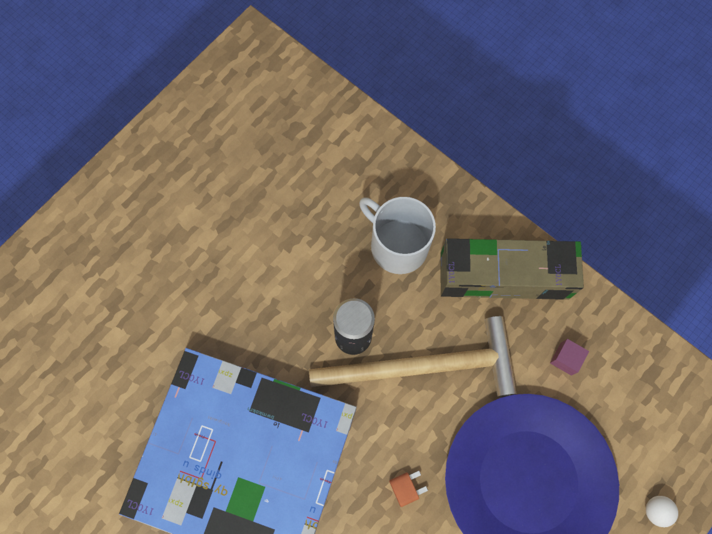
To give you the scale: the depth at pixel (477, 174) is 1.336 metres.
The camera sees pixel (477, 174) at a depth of 1.336 metres.
